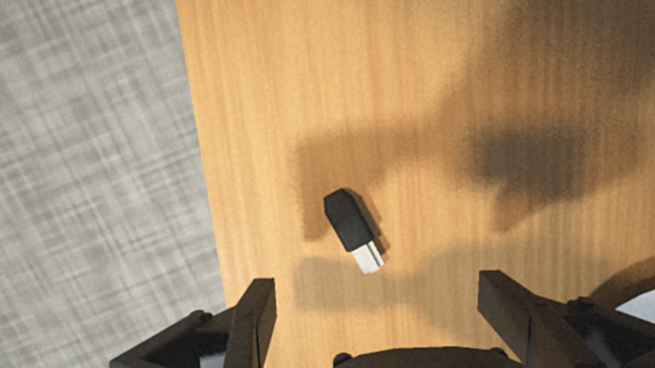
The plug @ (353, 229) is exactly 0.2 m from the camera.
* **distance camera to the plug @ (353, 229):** 0.2 m
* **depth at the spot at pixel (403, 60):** 0.2 m
